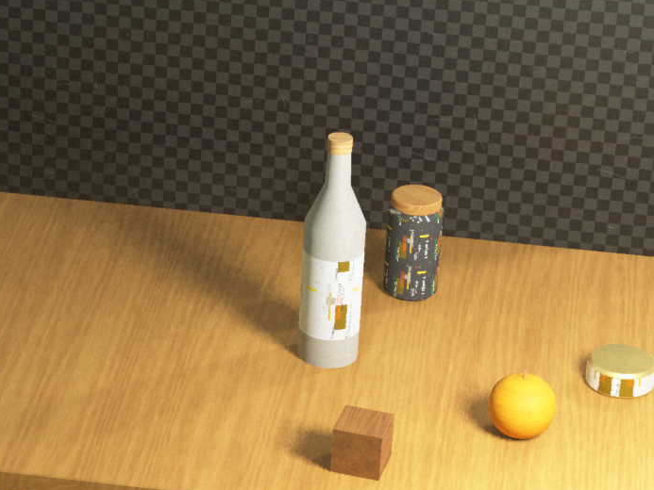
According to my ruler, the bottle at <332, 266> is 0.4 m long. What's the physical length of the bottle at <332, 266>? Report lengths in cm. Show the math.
True span ≈ 40.0 cm (your figure)
Answer: 40.0 cm
